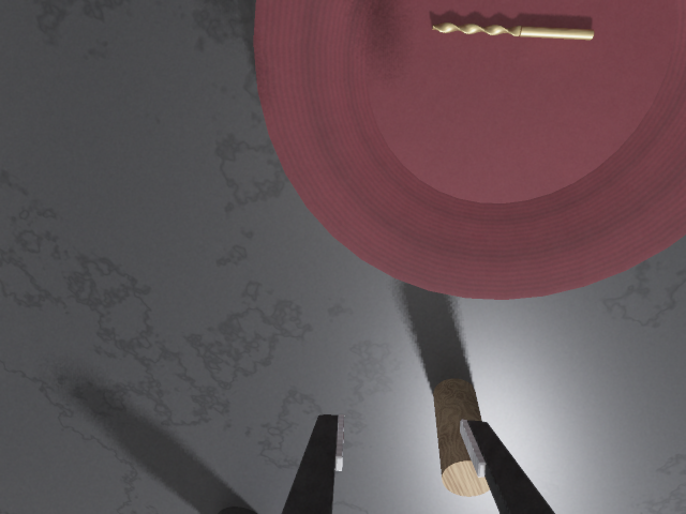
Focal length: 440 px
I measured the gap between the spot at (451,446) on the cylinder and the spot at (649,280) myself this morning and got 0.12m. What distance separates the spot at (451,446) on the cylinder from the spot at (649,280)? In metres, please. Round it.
0.12
